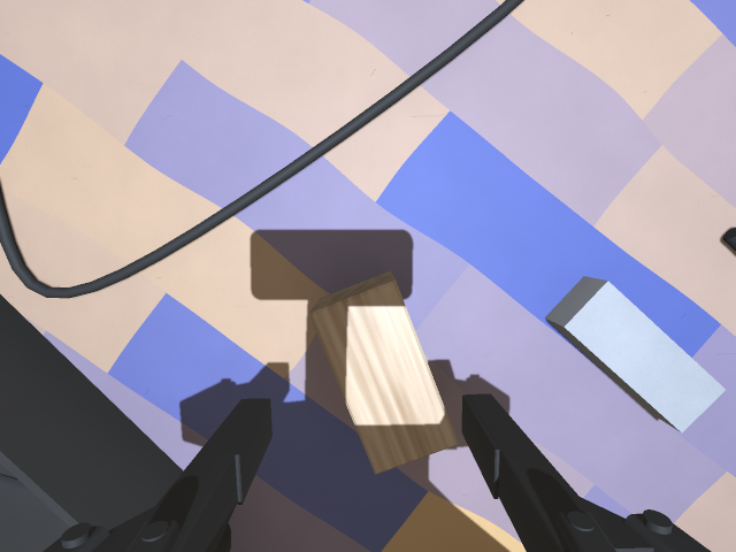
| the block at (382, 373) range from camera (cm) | 16.4 |
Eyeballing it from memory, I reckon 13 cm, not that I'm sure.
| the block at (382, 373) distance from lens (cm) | 16.4 |
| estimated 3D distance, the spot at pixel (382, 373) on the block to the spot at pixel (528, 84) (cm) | 16.3 |
